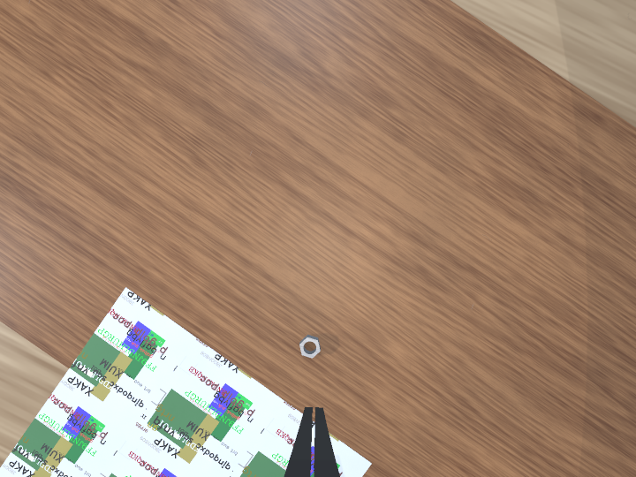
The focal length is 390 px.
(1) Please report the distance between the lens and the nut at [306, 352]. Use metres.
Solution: The camera is 0.266 m from the nut at [306, 352].
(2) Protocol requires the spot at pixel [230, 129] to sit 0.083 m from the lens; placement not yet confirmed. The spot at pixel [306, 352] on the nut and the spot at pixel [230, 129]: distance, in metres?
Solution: Looks like 0.16 m.
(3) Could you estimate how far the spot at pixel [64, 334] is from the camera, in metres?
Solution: It's about 0.273 m away.
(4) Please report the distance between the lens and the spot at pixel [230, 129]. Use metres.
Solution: Estimated at 0.266 m.
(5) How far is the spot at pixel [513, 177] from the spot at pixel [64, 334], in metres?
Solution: approx 0.328 m
